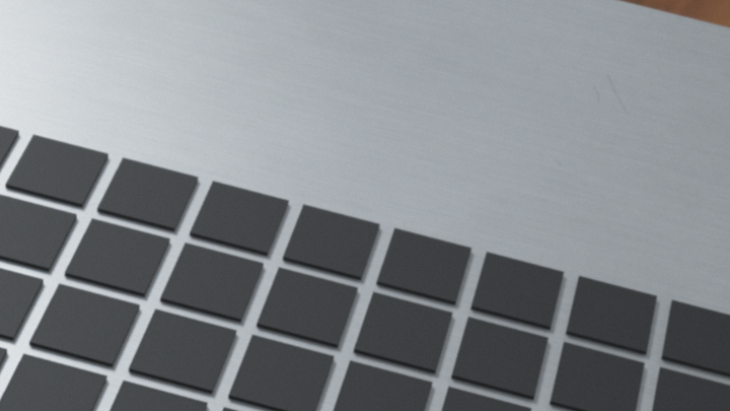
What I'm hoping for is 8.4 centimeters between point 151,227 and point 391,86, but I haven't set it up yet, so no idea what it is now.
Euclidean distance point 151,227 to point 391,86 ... 7 centimeters.
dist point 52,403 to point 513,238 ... 10.2 centimeters.
